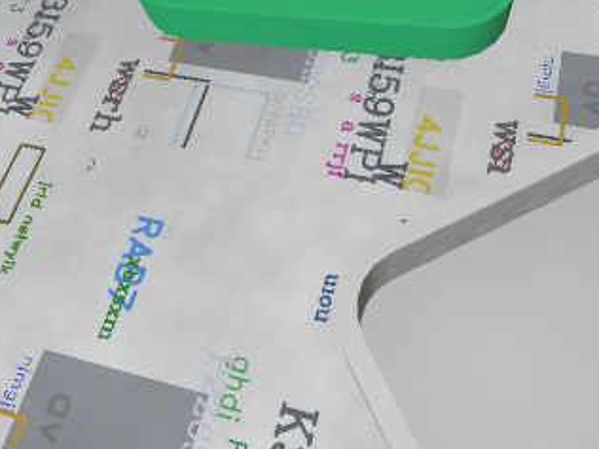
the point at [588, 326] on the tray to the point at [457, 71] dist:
110 mm
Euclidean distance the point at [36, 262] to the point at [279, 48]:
130 mm
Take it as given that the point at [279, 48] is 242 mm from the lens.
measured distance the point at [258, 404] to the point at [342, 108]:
116 mm
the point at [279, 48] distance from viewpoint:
242 mm
